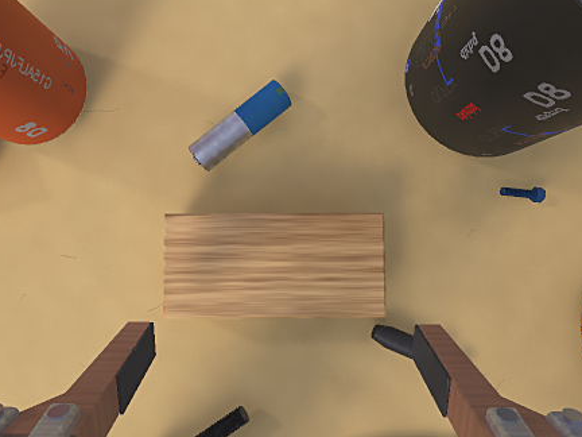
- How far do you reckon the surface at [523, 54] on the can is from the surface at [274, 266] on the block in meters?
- 0.109 metres
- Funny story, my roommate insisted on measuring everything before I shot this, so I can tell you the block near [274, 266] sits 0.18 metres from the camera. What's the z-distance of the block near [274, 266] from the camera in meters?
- 0.18 metres
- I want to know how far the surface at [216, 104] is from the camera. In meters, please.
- 0.214 metres
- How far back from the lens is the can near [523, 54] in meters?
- 0.124 metres
